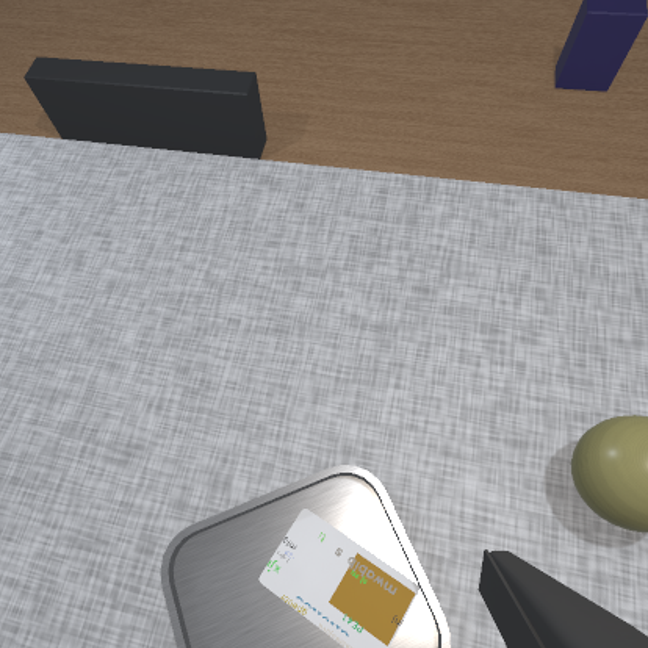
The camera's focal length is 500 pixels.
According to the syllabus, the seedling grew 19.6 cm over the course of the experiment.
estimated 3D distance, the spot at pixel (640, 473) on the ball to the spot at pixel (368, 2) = 234.8 cm
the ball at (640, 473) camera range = 27.4 cm
